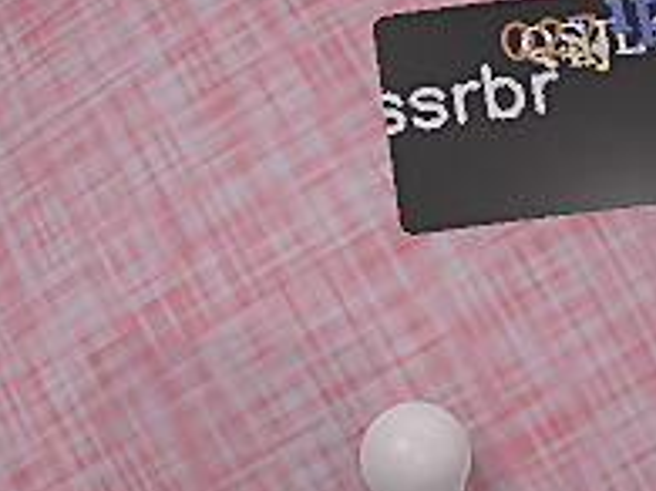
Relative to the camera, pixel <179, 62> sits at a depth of 204 mm.
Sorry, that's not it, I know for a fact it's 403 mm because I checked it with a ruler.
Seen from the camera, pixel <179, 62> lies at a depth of 403 mm.
